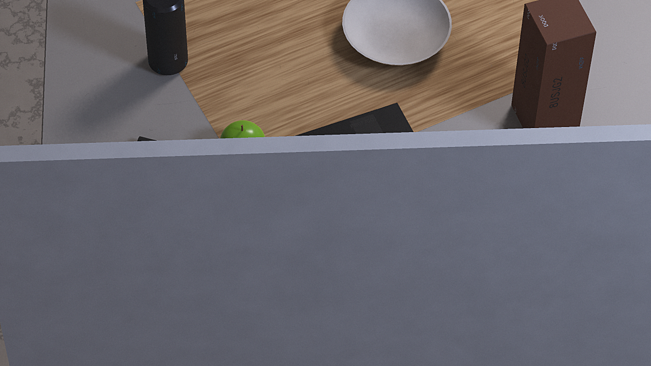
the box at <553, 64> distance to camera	8.5 feet.
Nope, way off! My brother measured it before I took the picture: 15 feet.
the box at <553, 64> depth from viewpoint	15 feet.
